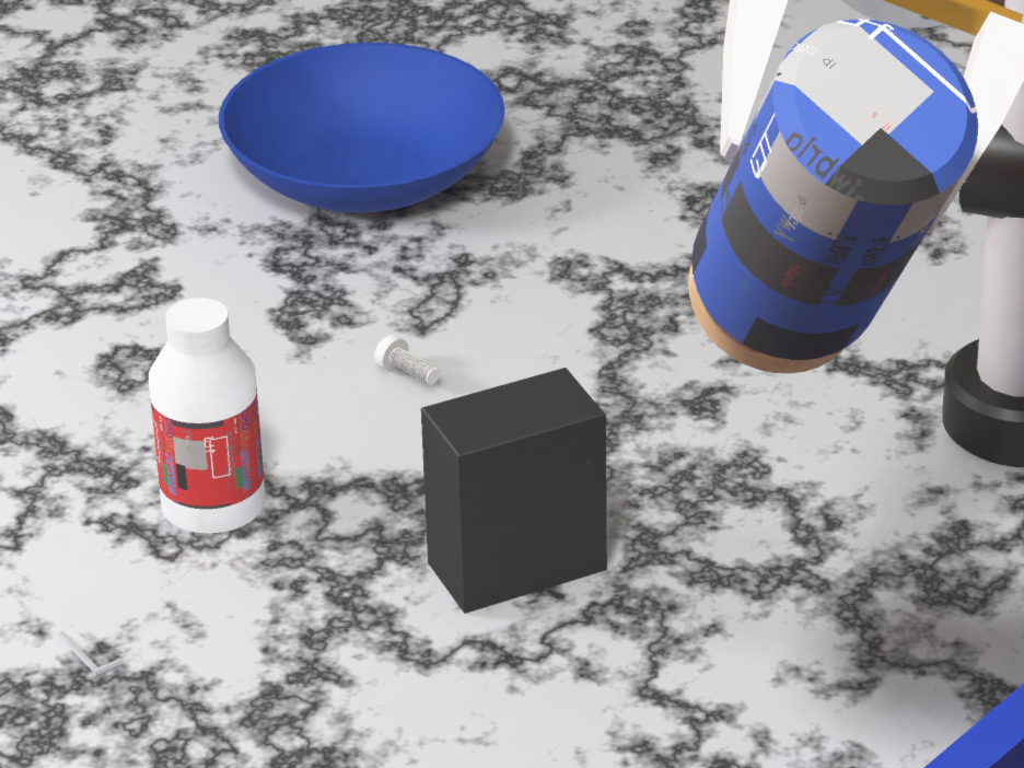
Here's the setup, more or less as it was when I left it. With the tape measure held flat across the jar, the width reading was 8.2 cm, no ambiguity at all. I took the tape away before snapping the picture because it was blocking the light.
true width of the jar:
8.2 cm.
